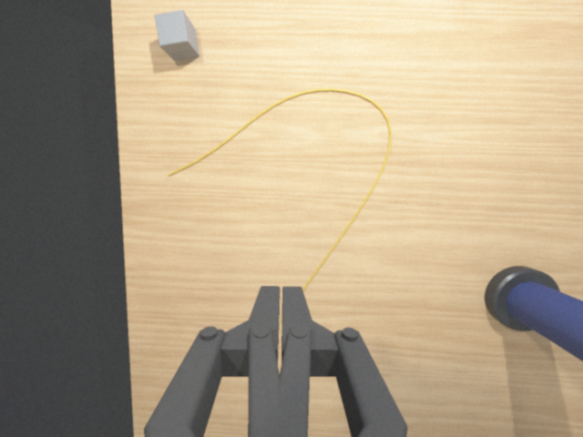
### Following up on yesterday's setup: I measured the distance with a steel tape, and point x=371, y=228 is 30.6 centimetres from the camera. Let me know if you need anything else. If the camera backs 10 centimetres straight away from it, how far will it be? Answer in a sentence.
It works out to 40.6 centimetres.

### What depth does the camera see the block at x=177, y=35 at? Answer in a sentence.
The block at x=177, y=35 is at a depth of 26.1 centimetres.

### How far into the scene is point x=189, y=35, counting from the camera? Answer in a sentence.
Point x=189, y=35 is at a depth of 27 centimetres.

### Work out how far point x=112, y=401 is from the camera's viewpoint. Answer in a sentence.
The camera is separated from point x=112, y=401 by 113.7 centimetres.

